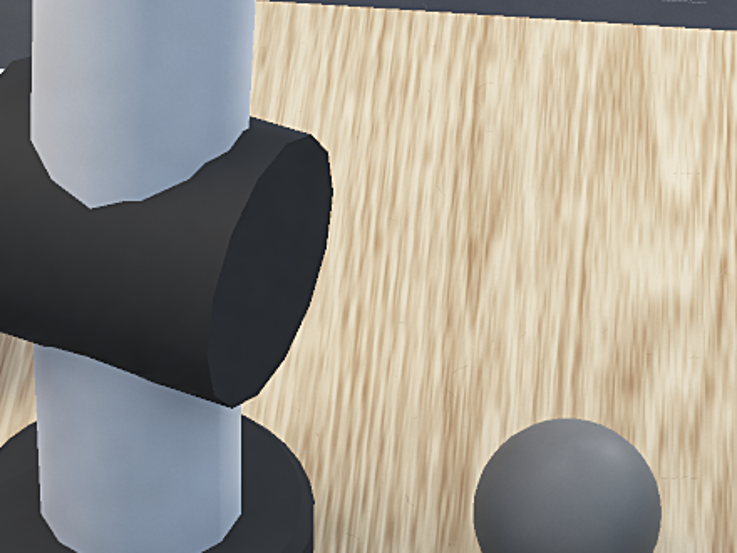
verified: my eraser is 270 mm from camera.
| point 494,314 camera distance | 1172 mm |
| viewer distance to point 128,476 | 1001 mm |
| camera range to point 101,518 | 1013 mm |
